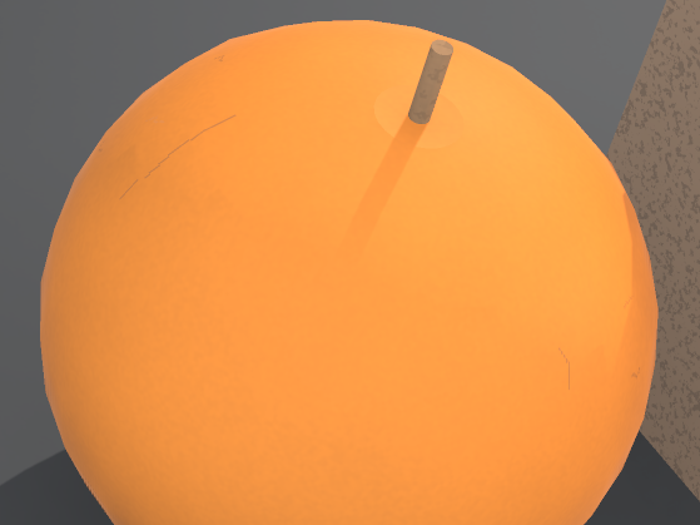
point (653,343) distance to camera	426mm.
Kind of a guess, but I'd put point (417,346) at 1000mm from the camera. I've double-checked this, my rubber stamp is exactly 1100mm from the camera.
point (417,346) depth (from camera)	399mm.
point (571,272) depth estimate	408mm.
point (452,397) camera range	400mm.
